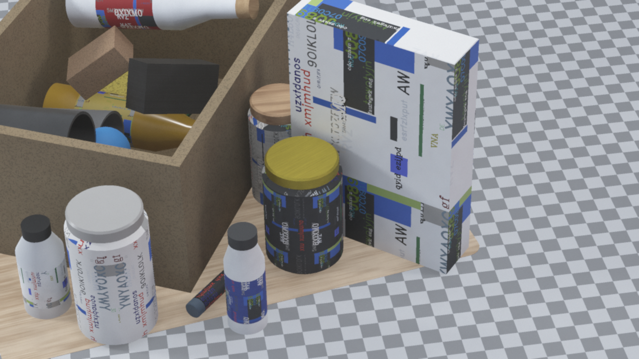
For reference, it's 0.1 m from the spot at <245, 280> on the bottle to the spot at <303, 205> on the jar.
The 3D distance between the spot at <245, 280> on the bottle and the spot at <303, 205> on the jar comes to 0.1 m.
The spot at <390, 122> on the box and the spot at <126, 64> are 0.3 m apart.
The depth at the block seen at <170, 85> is 1.7 m.
